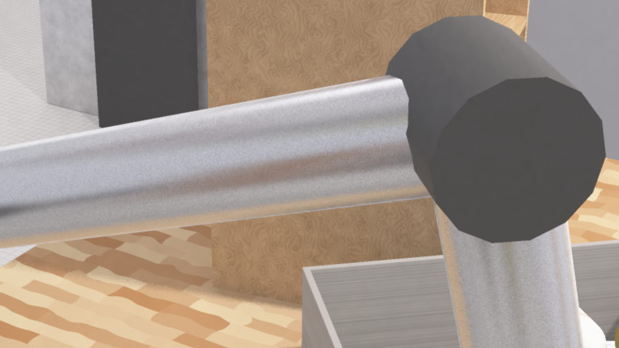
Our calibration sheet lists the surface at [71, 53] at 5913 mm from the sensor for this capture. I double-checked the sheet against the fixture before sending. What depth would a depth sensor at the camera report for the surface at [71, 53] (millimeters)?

5913 mm

